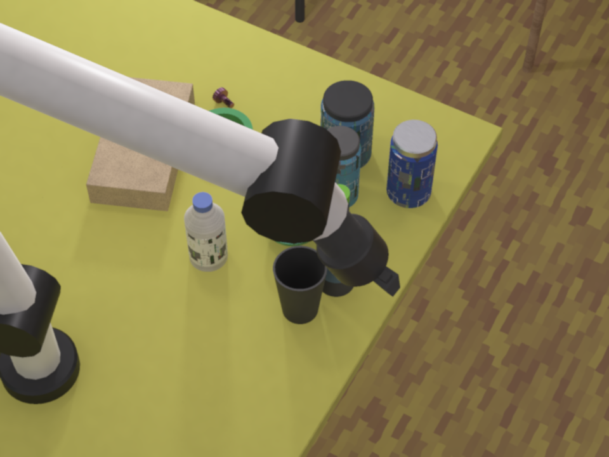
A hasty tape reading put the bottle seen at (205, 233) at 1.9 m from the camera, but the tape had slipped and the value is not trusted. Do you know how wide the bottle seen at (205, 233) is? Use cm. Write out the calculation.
Depth ≈ 189.4 cm
Endpoints: (186, 234), (225, 229)
Size in pixels = √((225 − 186)² + (234 − 229)²) = 39 px
Focal length ≈ 1230 px
Physical size = depth × size in pixels ÷ focal length = 189.4 × 39 ÷ 1230 = 6.0 cm
